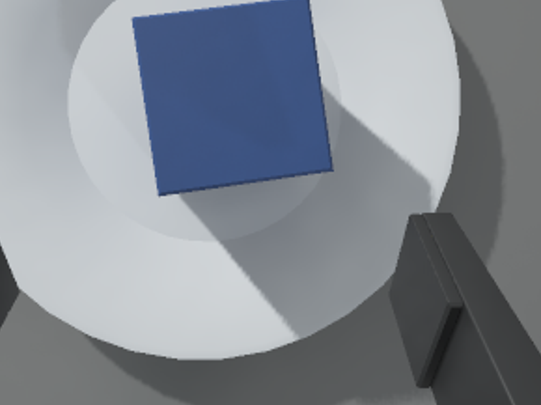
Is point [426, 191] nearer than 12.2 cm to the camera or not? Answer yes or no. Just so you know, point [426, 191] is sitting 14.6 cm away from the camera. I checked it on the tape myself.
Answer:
No.
